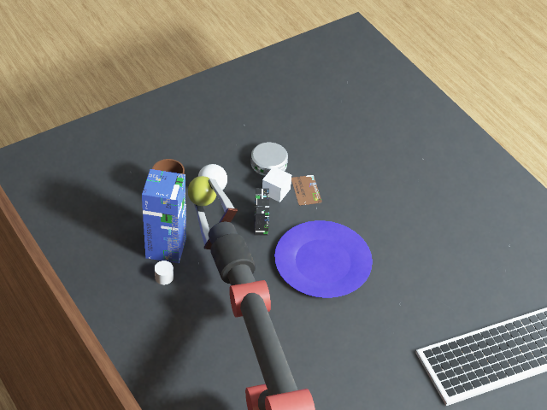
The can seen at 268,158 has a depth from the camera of 2.36 m.
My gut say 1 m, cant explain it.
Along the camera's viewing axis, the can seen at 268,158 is 2.36 m out.
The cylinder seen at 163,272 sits 2.14 m from the camera.
